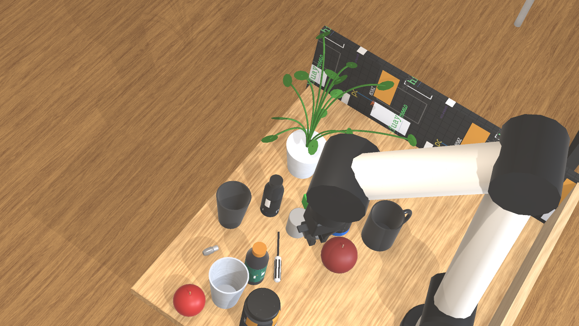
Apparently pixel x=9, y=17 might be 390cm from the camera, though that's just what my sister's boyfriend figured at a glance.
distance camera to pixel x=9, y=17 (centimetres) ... 290
